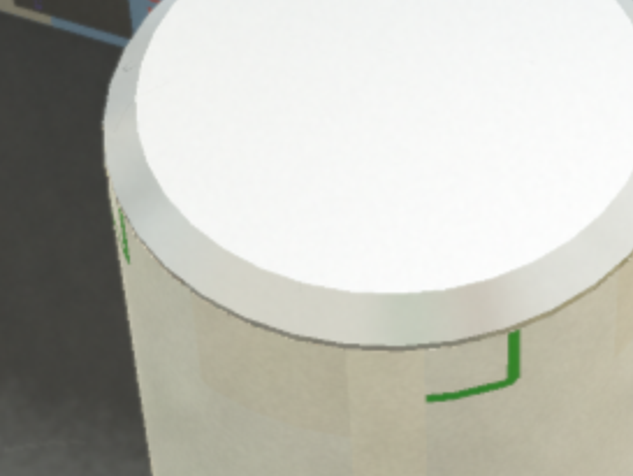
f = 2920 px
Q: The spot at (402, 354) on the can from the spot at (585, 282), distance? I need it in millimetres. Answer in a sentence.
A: The distance from the spot at (402, 354) on the can to the spot at (585, 282) is 21mm.
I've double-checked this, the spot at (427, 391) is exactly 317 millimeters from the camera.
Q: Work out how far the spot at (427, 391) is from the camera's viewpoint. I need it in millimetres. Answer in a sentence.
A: In camera coordinates, the spot at (427, 391) has a depth of 317mm.
